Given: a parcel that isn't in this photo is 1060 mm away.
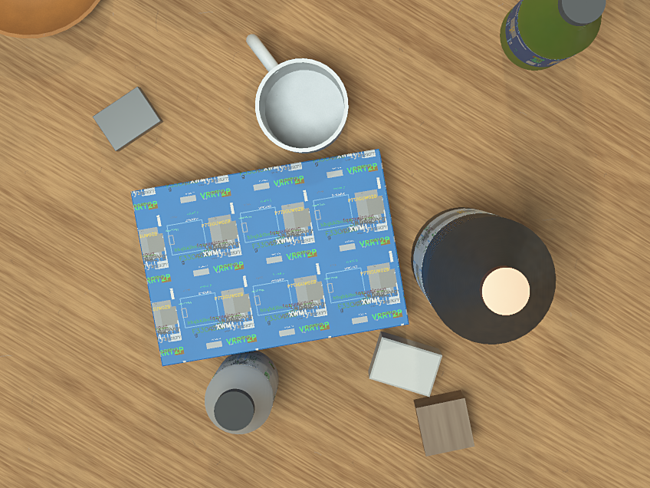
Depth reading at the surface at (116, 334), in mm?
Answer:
1157 mm
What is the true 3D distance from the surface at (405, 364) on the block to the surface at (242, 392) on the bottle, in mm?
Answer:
163 mm
